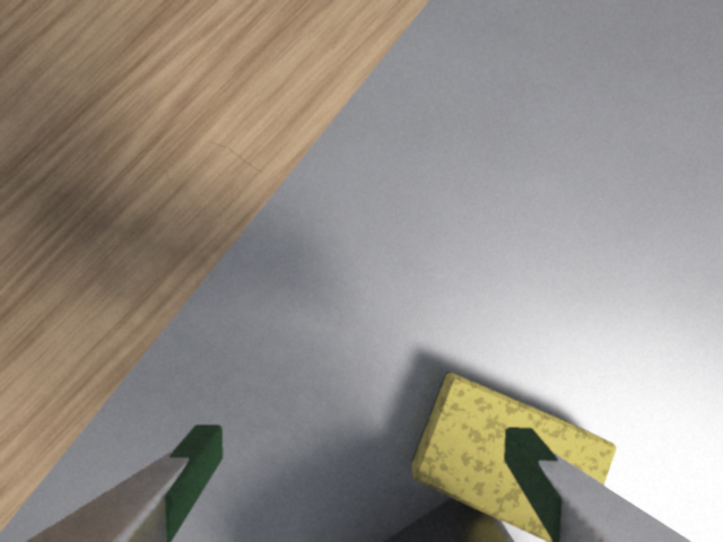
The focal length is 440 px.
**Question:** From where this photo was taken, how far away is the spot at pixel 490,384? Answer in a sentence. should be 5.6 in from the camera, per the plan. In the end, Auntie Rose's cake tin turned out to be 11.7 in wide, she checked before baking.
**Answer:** The camera is 9.8 in from the spot at pixel 490,384.

